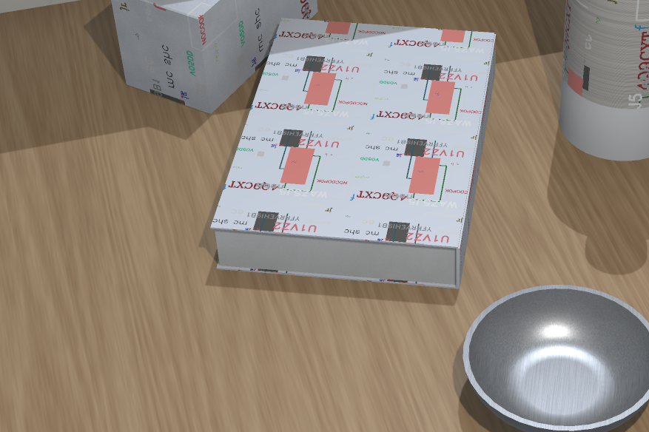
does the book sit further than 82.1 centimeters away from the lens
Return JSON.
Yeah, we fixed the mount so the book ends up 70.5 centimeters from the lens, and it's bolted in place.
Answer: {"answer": false}
